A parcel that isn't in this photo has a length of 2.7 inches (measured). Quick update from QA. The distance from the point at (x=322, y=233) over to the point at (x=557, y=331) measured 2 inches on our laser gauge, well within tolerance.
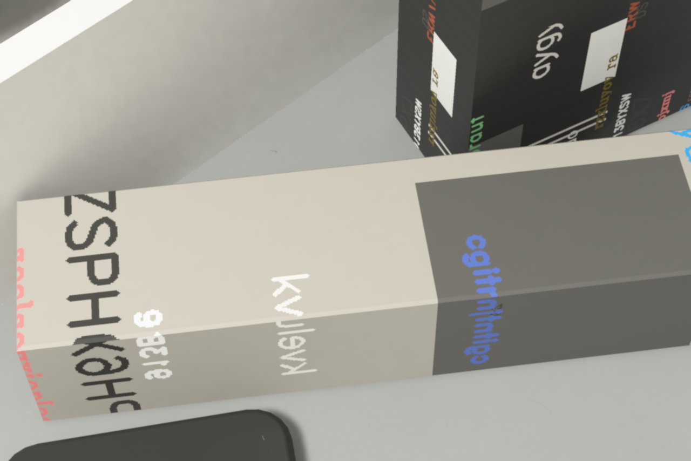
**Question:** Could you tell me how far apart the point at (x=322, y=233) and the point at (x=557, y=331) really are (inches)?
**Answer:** I get 2 inches.

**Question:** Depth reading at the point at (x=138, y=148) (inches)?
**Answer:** That's 12.1 inches.

